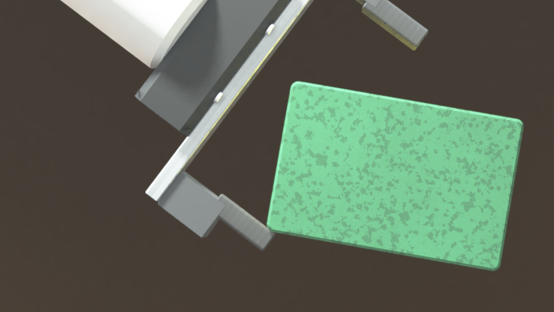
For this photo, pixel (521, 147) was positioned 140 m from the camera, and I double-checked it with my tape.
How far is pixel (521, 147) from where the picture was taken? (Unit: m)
140 m can't be right. It looks like about 1.054 m.
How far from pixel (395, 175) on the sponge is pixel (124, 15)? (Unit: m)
0.124 m
